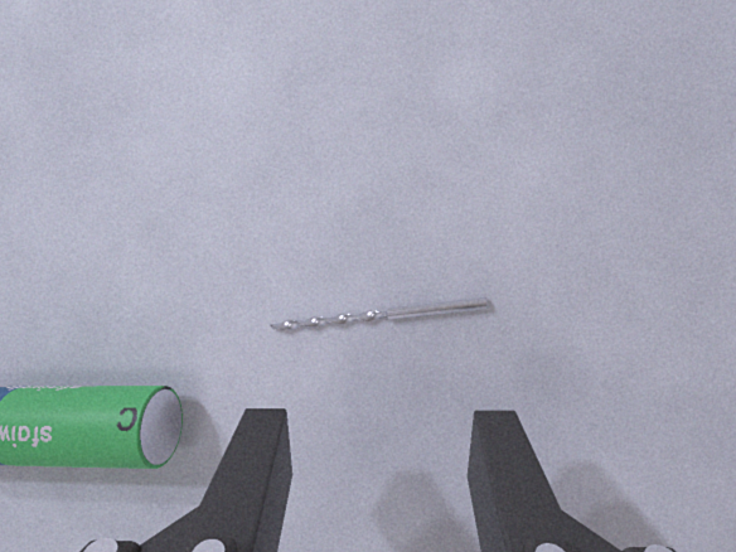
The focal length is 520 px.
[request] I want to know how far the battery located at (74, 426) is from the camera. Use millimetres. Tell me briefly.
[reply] 131 millimetres from the camera.
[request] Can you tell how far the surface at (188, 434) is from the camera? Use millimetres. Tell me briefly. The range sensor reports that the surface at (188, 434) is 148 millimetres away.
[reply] The stated value is 148 millimetres.
